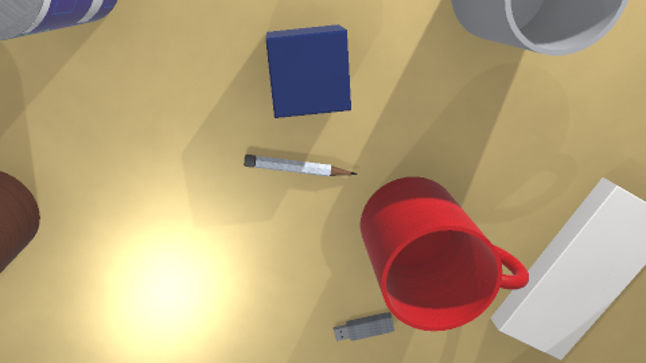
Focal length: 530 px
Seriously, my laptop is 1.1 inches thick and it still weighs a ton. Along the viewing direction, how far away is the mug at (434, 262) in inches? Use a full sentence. The z-distance from the camera to the mug at (434, 262) is 16.9 inches.
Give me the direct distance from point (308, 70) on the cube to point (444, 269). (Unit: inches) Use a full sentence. A string stretched from point (308, 70) on the cube to point (444, 269) would measure 7.5 inches.
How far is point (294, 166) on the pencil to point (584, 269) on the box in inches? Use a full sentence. The distance from point (294, 166) on the pencil to point (584, 269) on the box is 9.7 inches.
